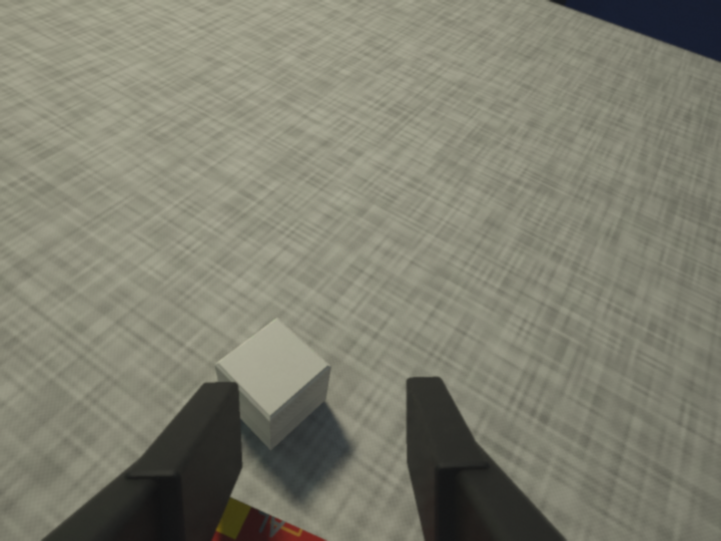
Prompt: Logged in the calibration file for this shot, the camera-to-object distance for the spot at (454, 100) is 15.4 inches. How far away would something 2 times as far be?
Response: 30.8 inches

